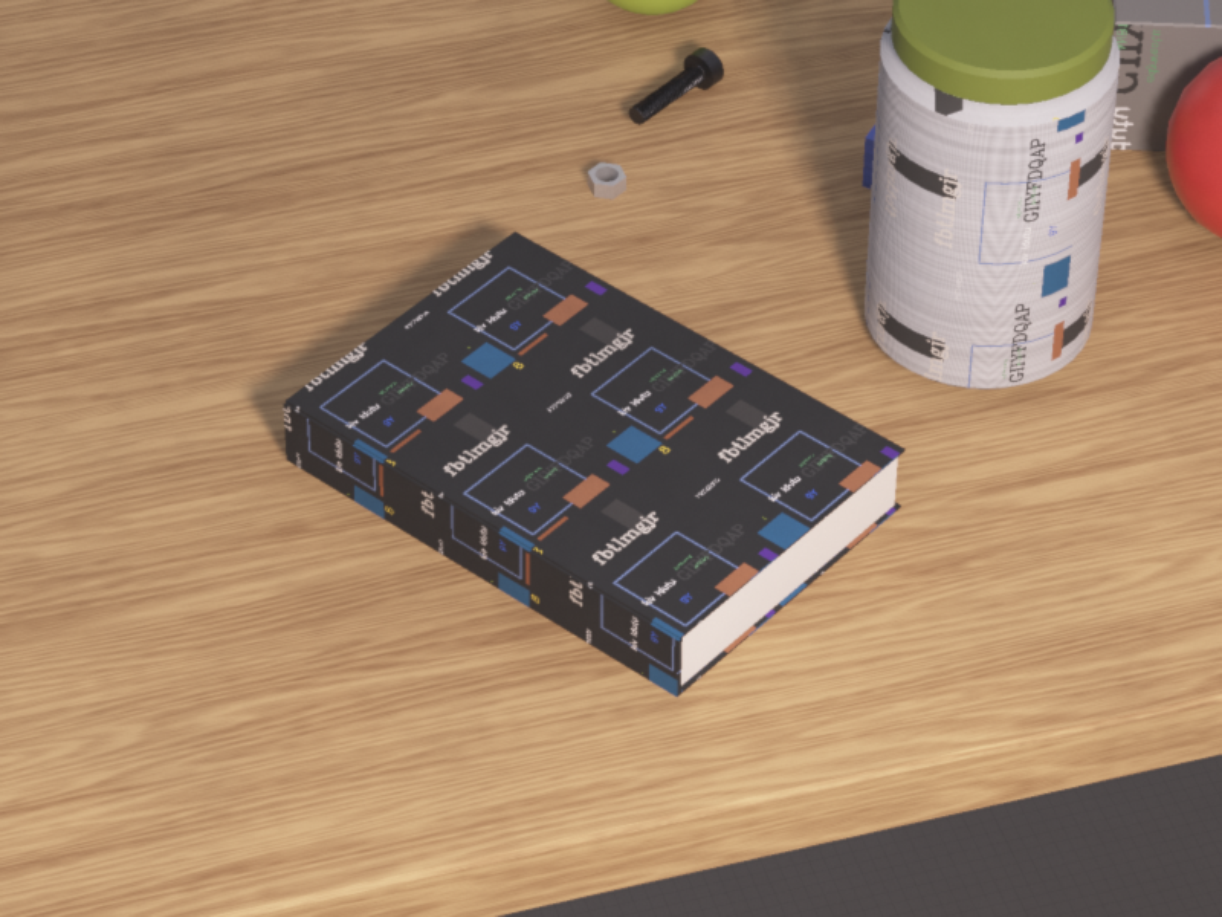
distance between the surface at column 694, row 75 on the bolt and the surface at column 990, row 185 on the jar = 0.2 m
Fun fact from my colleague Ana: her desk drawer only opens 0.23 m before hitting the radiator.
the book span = 0.2 m
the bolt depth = 1.8 m
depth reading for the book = 1.6 m
